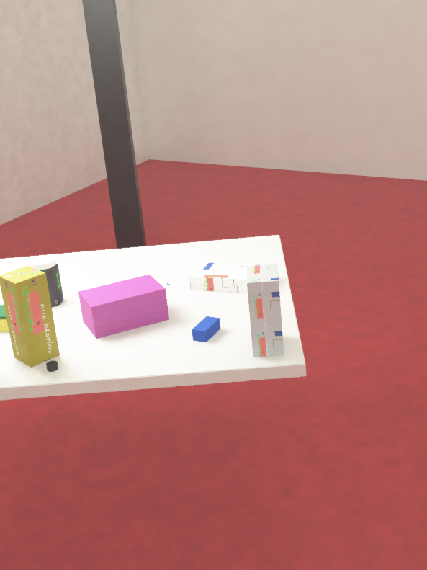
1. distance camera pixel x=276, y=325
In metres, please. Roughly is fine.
1.8 meters
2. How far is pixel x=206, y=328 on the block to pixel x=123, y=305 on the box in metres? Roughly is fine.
0.2 meters
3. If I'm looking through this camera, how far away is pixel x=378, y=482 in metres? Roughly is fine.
2.4 meters
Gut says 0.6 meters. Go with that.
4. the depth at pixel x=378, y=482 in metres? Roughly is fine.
2.4 meters
